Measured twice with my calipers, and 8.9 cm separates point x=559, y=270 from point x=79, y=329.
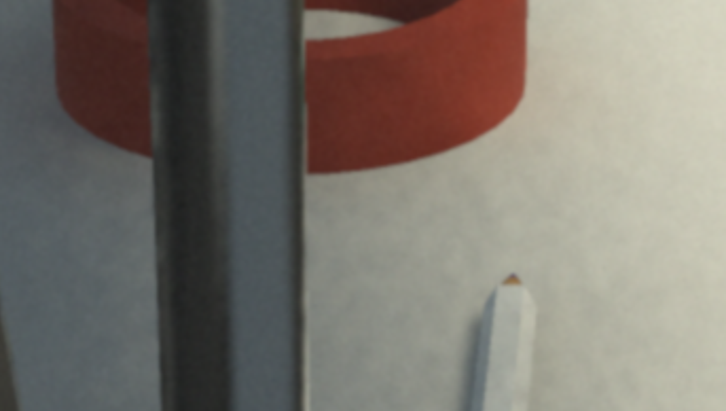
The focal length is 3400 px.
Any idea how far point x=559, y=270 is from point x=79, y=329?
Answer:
8.9 cm
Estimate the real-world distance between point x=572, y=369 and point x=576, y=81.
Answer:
12.8 cm
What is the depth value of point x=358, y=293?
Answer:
61.3 cm
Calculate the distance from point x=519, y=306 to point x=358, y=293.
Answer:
3.7 cm
